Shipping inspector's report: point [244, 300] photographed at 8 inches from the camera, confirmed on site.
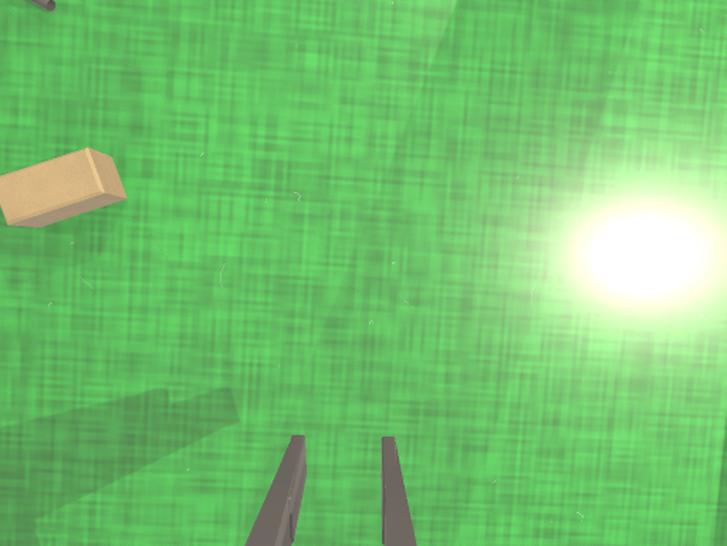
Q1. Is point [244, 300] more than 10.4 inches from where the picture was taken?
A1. No

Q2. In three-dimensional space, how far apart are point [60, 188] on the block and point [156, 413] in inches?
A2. About 4.1 inches

